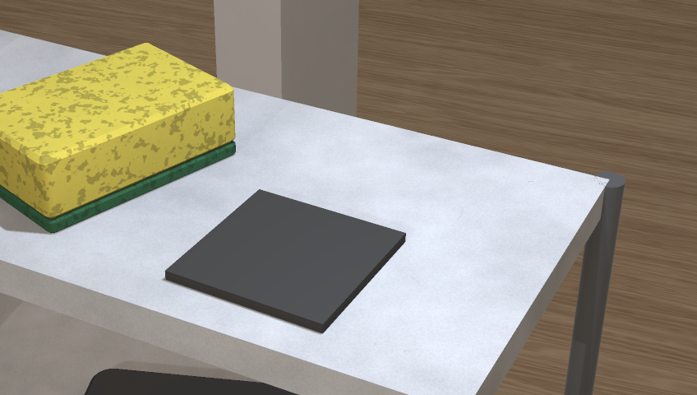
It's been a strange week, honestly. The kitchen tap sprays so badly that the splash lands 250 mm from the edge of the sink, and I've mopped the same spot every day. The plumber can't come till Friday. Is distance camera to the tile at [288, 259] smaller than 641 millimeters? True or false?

True

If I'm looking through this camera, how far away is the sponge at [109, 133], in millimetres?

492 millimeters

